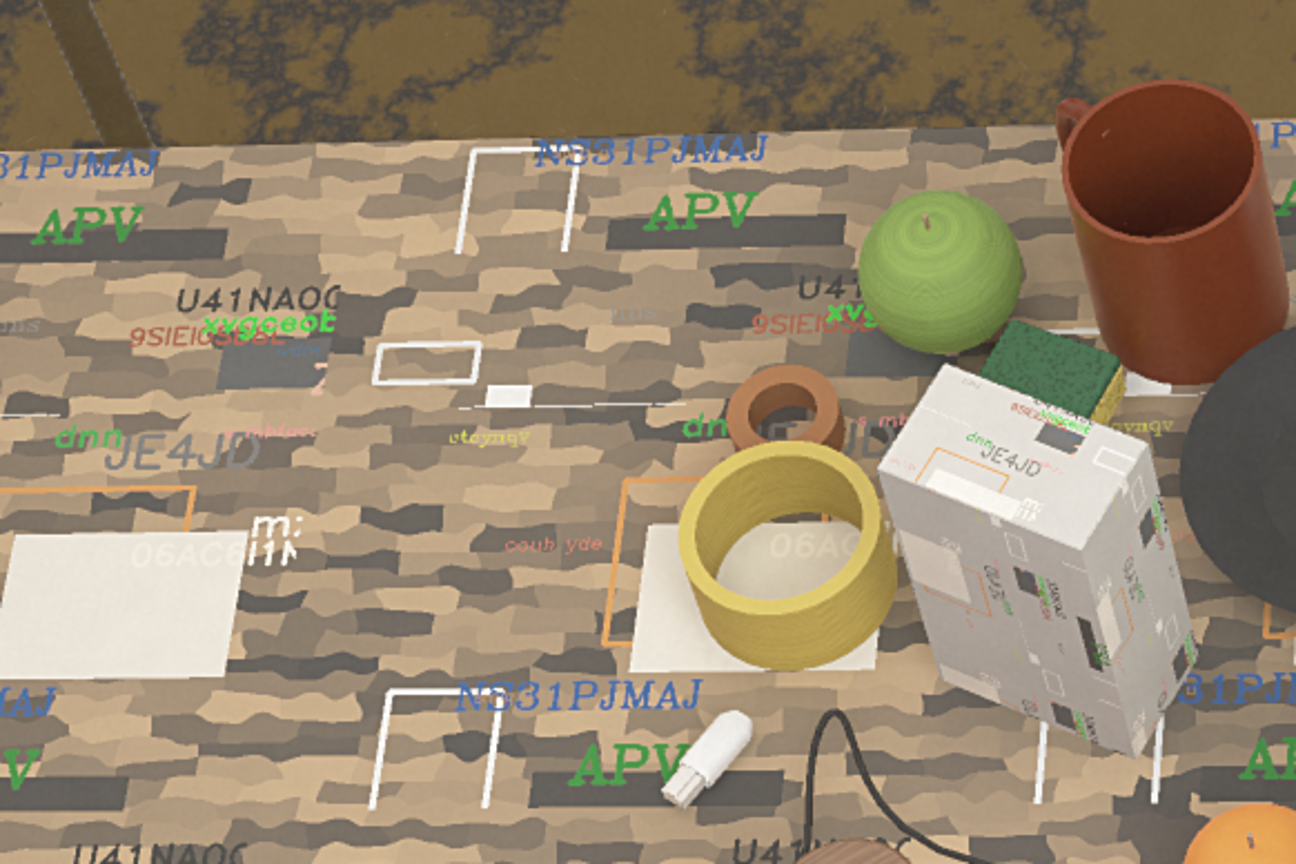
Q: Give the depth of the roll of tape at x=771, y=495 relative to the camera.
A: 9.3 feet
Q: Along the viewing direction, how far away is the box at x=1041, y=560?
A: 8.6 feet
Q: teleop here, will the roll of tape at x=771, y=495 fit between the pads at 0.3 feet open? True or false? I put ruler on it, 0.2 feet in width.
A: True
